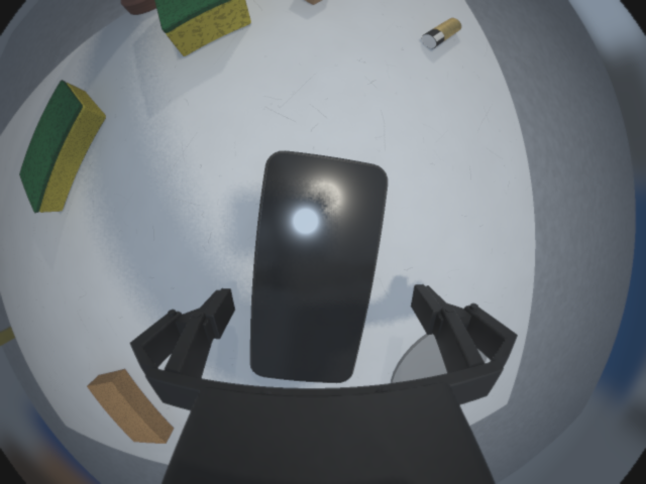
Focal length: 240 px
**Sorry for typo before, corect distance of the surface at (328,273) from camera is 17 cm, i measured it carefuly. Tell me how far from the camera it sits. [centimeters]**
The depth is 17 centimetres.

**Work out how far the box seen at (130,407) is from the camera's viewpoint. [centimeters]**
15.3 centimetres from the camera.

